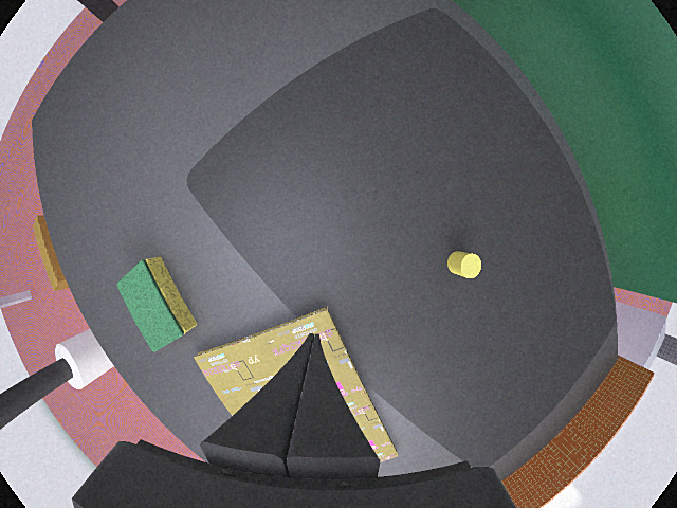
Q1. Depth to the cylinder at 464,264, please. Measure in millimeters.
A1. Relative to the camera, the cylinder at 464,264 sits at a depth of 209 mm.

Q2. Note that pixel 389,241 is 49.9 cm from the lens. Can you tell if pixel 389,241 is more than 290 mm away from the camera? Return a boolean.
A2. true

